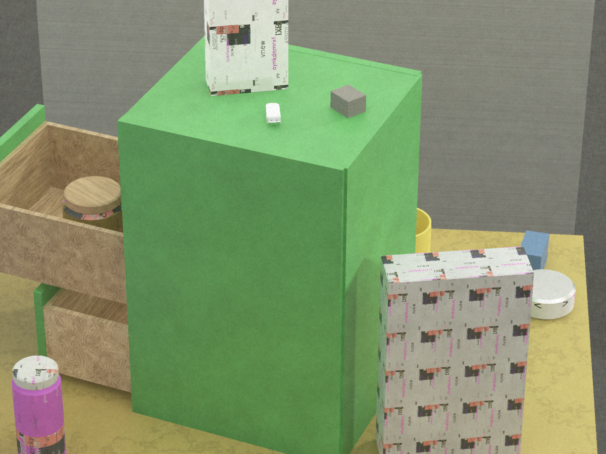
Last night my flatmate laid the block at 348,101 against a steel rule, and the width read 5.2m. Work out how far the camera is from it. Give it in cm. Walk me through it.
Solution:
5.2m can't be right, so I'll go by the picture.
Actual size ≈ 4.4 cm
Endpoints: (330, 101), (365, 101)
Size in the image = 365 − 330 = 35 px
Focal length ≈ 2060 px
Distance from the camera = focal length × actual size / size in the image = 2060 × 4.4 / 35 = 259.0 cm
